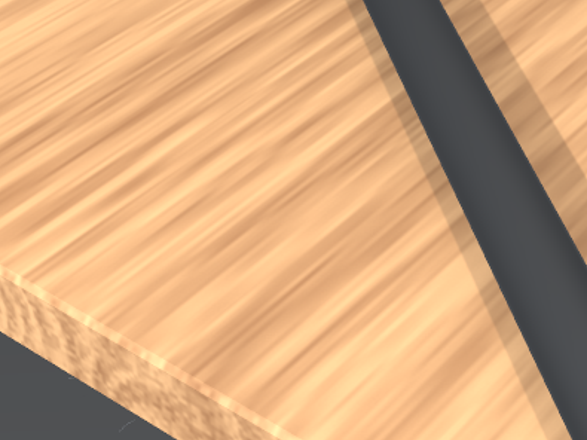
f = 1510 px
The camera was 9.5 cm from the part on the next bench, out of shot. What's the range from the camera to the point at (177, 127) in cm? 51.4 centimetres
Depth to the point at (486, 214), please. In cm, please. 44.2 centimetres
